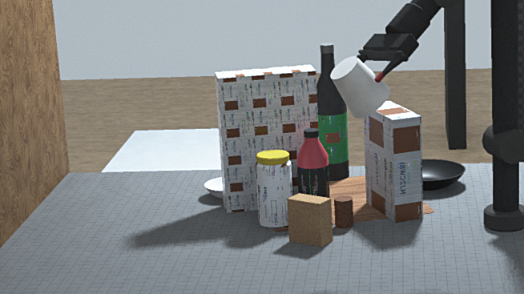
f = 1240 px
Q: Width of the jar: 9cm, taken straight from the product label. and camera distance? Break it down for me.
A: Physical span = 9.0 cm, as given
Opposite edges: (257, 190), (291, 188)
Span in pixels = √((291 - 257)² + (190 - 188)²) = 34 px
Depth = focal length × physical span / span in pixels = 1240 × 9.0 / 34 = 328.2 cm
